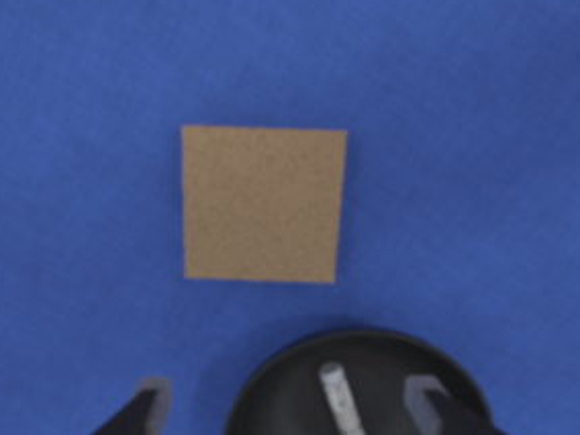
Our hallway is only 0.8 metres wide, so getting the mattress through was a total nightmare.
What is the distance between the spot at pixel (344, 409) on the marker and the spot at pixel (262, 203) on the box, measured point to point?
~0.16 metres
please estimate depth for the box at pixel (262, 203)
~0.27 metres
